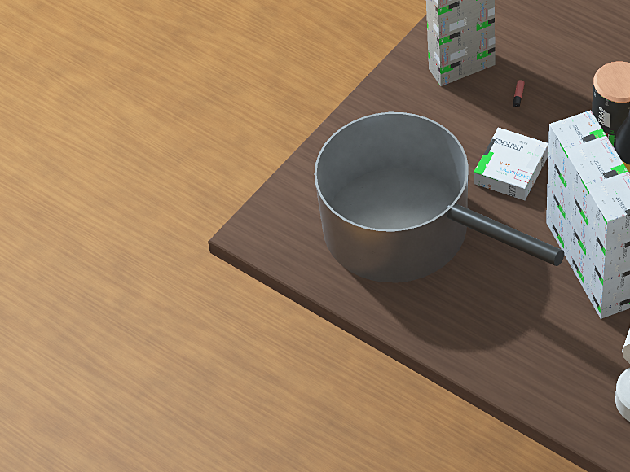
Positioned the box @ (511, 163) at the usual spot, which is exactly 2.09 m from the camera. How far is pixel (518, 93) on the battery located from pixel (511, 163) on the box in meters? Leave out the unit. 0.11
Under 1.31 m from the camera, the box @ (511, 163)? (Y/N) N.
